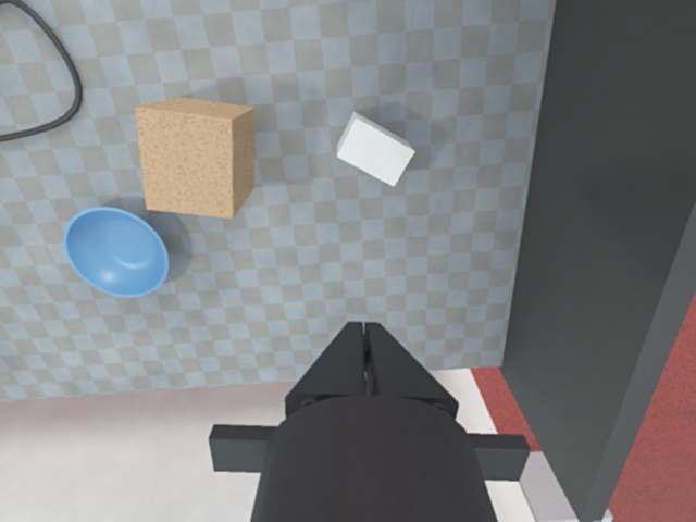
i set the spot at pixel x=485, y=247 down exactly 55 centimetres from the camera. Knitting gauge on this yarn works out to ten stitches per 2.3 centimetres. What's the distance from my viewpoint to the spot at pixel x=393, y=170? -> 43.2 centimetres
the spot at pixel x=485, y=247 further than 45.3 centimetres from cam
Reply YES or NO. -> YES
